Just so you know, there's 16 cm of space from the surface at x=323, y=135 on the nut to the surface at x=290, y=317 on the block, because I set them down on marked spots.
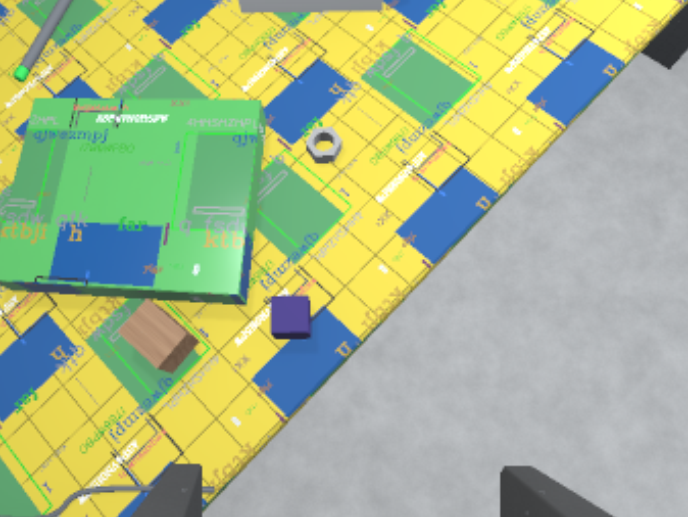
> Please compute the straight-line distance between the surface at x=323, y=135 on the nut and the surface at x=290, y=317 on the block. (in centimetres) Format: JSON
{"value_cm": 16}
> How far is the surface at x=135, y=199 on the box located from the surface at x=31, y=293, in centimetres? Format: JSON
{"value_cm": 12.2}
